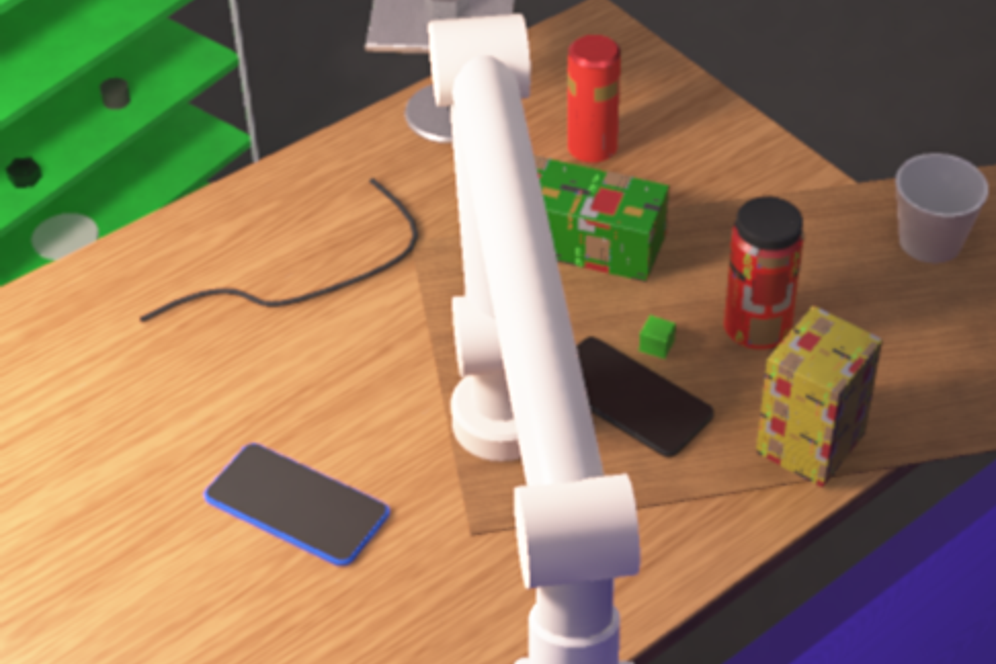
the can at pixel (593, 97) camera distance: 6.2 ft.
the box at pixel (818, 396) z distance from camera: 5.2 ft.
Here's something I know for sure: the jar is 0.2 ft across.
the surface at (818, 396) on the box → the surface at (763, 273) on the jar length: 0.5 ft.
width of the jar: 0.2 ft.
